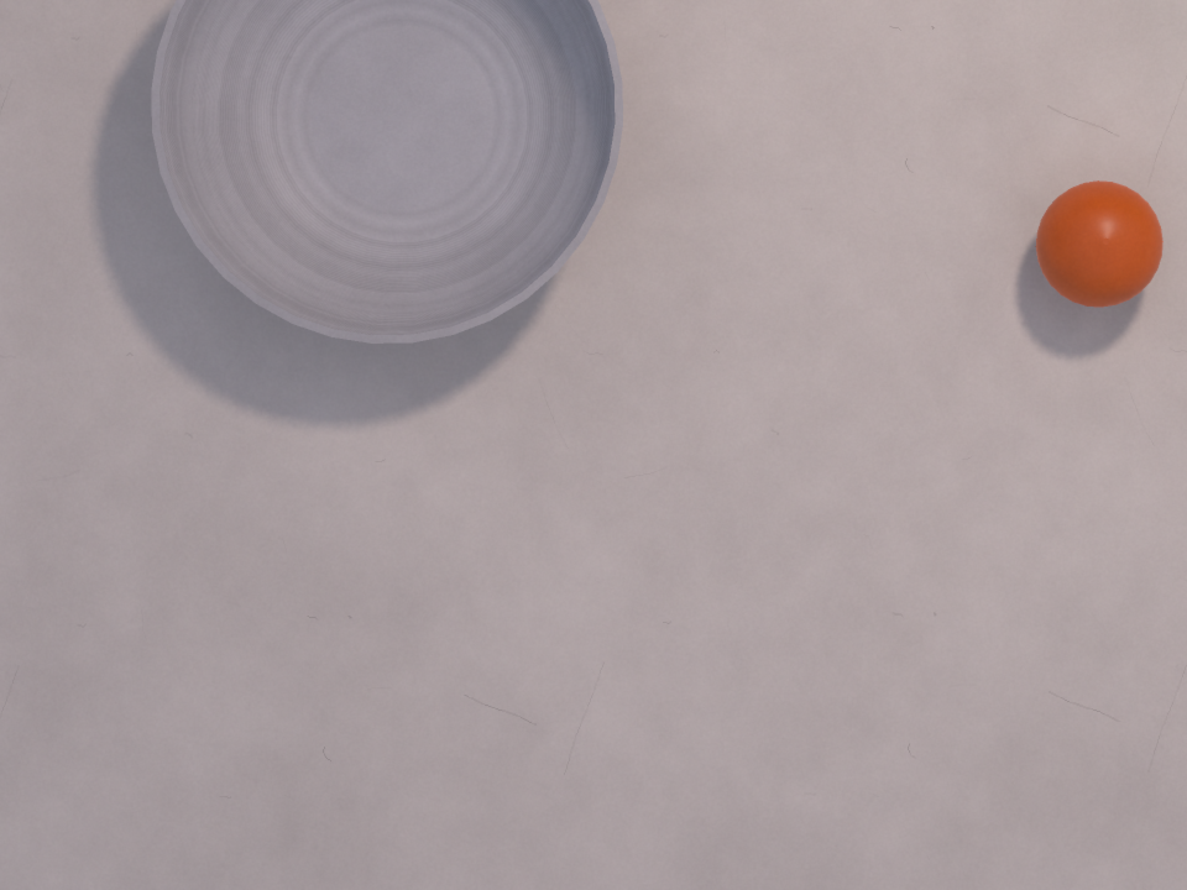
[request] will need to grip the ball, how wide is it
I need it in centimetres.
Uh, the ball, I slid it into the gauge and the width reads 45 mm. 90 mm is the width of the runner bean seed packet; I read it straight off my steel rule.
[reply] 4.5
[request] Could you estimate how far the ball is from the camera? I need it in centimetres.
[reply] 107.9
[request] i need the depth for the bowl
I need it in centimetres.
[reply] 112
